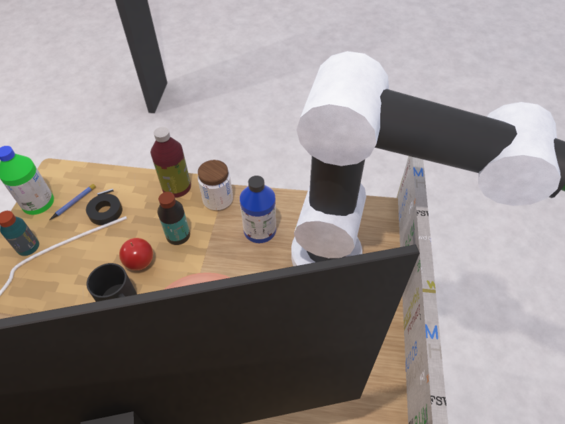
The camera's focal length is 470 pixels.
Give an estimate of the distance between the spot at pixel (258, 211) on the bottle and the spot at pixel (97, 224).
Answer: That's roughly 14.5 inches.
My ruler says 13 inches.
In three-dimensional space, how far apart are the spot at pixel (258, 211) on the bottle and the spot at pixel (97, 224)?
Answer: Straight line: 13 inches.
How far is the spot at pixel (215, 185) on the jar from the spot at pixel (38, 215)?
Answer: It comes to 14.3 inches.
